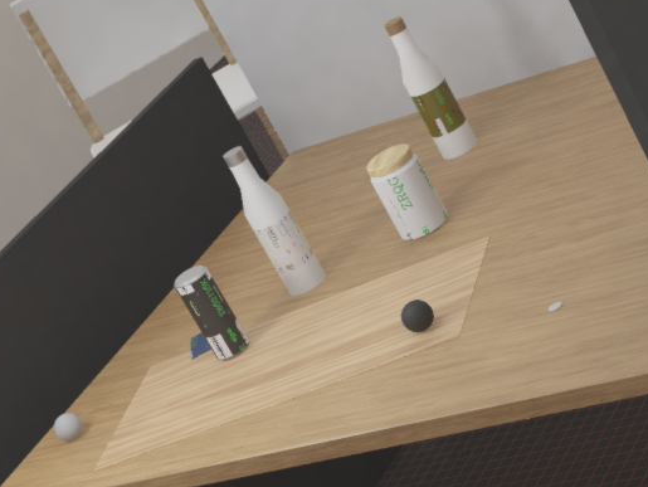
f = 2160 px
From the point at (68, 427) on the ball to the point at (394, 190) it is 0.57 meters.
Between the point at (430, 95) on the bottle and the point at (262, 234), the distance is 0.38 meters.
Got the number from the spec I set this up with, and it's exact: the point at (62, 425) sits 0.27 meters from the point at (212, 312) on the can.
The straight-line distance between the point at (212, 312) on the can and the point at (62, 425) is 0.27 meters.
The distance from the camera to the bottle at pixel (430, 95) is 3.28 meters.
